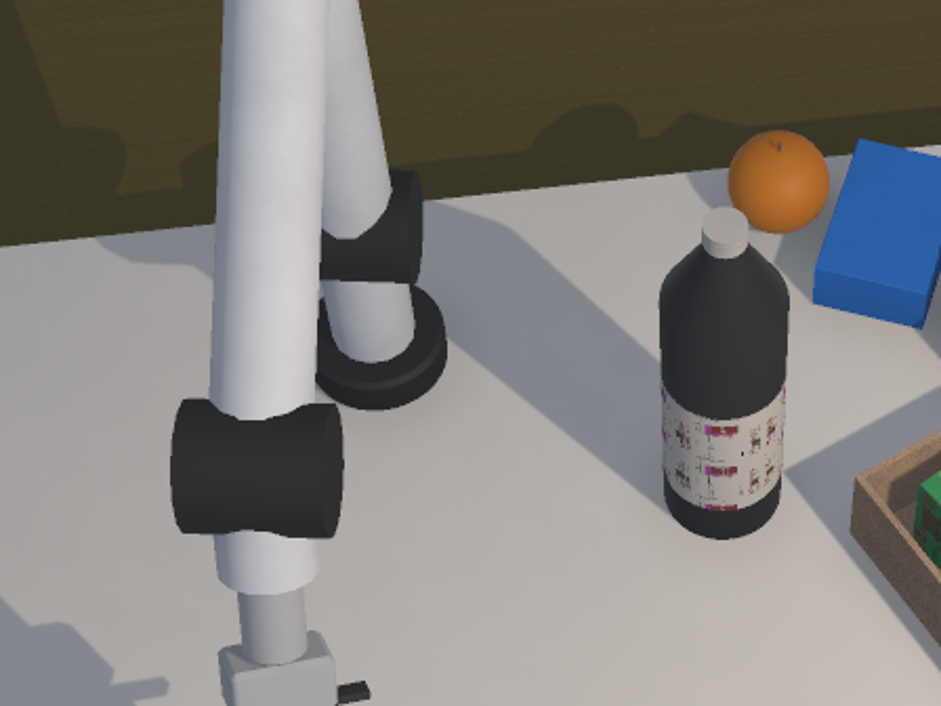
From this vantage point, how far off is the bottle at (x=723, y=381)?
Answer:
~1.73 meters
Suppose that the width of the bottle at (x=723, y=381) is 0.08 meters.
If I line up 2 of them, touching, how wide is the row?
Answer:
0.16 meters
